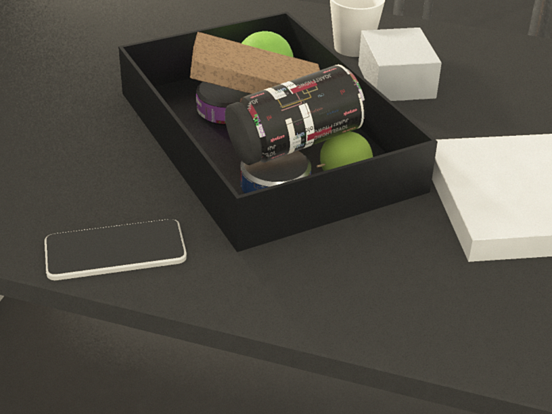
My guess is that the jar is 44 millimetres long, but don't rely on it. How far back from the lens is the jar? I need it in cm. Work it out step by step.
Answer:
Actual size ≈ 16.1 cm
Opposite edges: (230, 138), (362, 92)
Size in pixels = √((362 - 230)² + (138 - 92)²) = 140 px
Focal length ≈ 920 px
Distance from the camera = focal length × actual size / size in pixels = 920 × 16.1 / 140 = 105.8 cm
